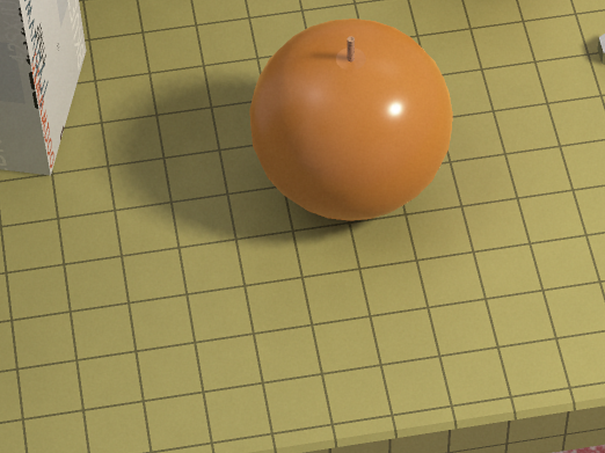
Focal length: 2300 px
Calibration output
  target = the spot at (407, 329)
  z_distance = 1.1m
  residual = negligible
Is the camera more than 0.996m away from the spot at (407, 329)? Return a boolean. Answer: True
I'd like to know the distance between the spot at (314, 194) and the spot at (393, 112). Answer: Around 0.055m.
